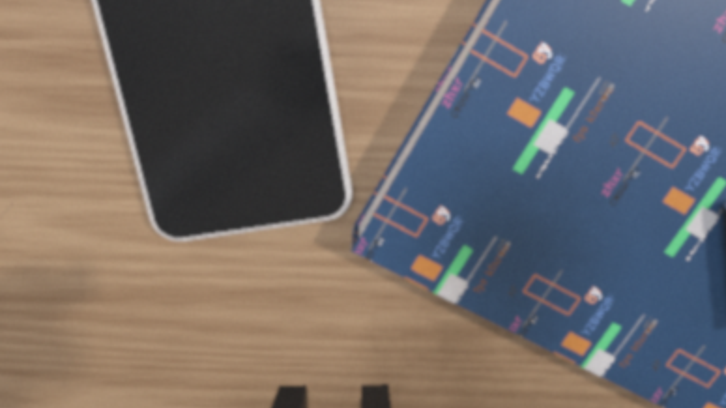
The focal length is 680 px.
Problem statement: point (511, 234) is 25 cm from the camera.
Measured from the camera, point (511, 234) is 25 cm away.
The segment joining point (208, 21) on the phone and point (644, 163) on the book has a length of 16.4 cm.
